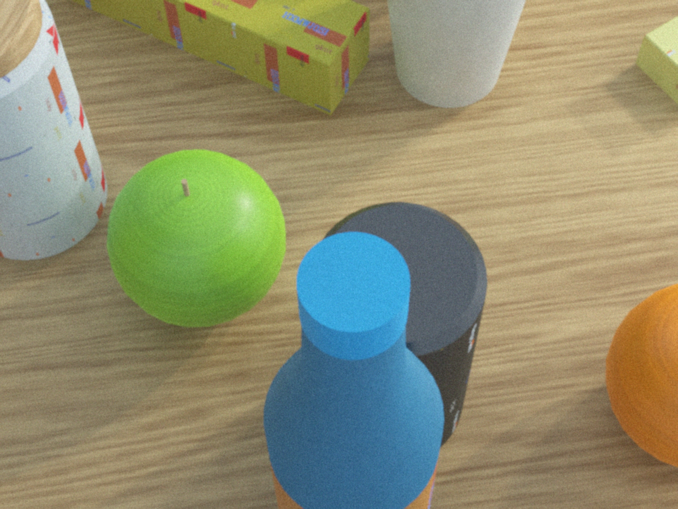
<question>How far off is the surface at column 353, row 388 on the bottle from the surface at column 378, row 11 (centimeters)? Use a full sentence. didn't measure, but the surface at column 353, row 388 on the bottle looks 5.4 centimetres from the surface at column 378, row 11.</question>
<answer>Between the surface at column 353, row 388 on the bottle and the surface at column 378, row 11, the distance is 36.8 centimetres.</answer>
